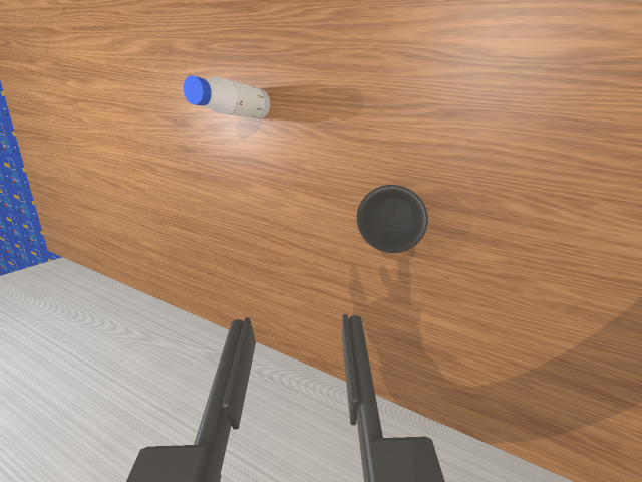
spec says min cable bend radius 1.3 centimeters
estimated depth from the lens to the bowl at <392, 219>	40.2 centimeters
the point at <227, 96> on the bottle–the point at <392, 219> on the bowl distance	27.1 centimeters
